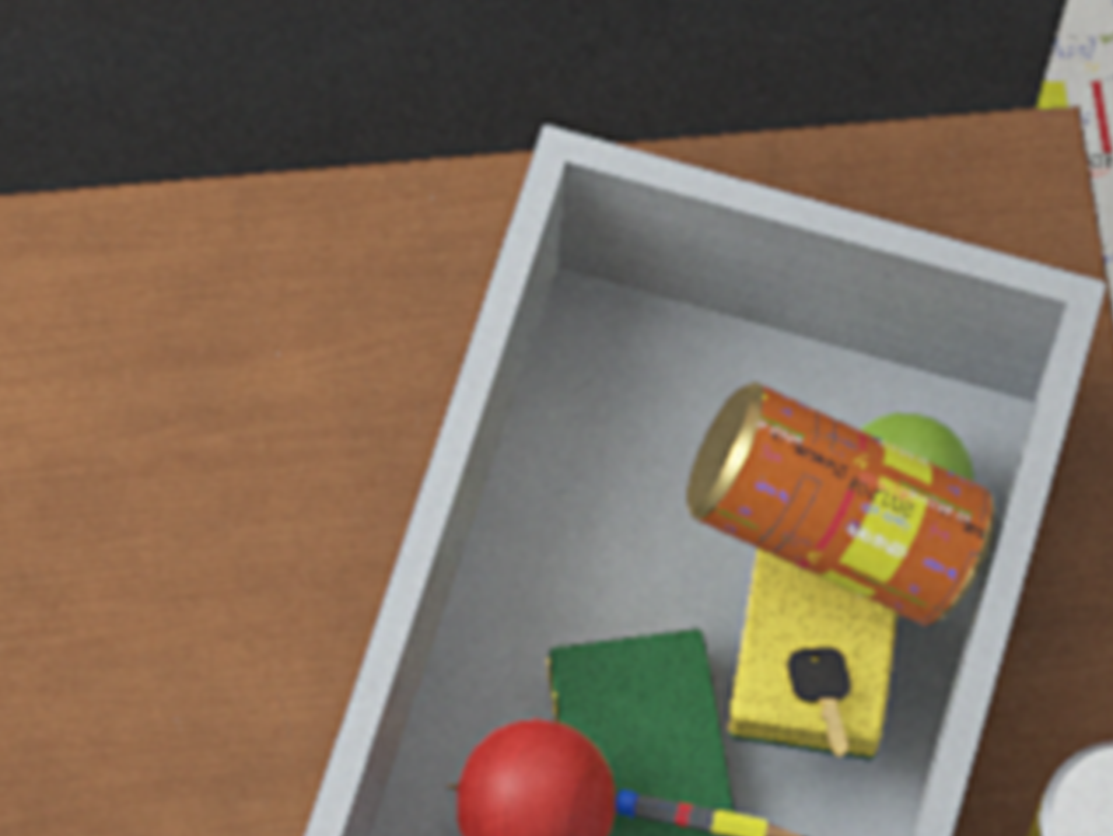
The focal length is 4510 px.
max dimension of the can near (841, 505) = 0.13 meters.
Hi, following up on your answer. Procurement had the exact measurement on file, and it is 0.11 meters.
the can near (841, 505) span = 0.11 meters.
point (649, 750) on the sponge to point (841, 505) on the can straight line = 0.13 meters.
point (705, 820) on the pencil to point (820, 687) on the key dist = 0.07 meters.
